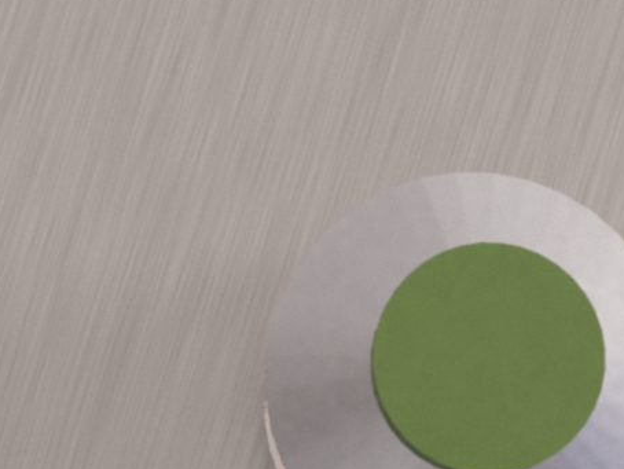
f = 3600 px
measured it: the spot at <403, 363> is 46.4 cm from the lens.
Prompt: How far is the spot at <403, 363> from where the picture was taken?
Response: 46.4 cm

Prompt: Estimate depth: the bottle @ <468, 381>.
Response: around 46.4 cm

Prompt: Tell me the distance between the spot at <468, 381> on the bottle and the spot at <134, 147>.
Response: around 14.4 cm

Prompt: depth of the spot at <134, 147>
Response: around 59.5 cm

